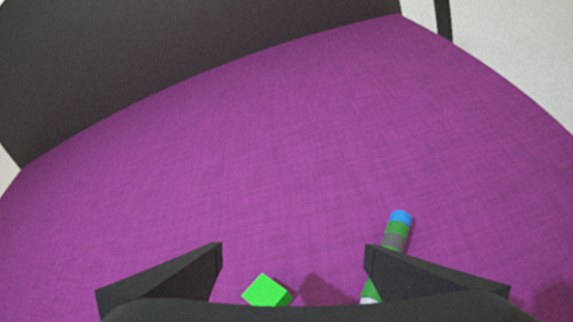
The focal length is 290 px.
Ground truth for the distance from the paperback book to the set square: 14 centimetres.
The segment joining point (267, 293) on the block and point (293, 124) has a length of 24.1 centimetres.
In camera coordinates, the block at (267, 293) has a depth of 19.7 centimetres.
